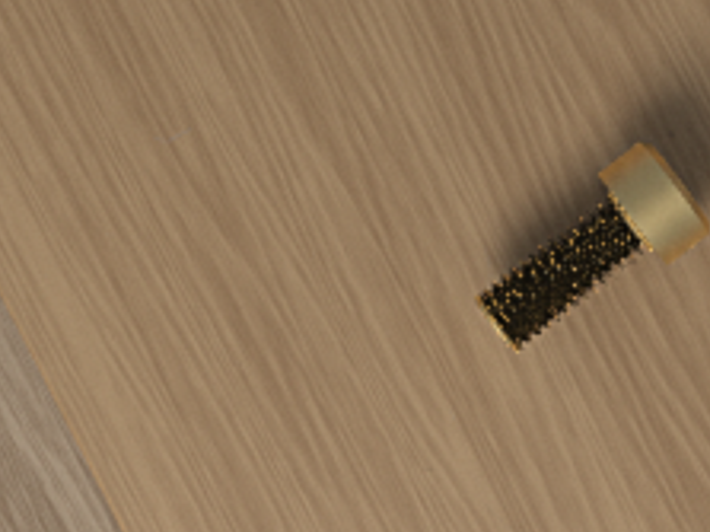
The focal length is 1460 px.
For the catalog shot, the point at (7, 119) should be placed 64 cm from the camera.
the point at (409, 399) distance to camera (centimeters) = 41.6
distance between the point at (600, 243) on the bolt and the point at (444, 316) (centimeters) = 5.5
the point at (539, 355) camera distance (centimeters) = 40.8
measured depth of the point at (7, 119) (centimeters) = 43.5
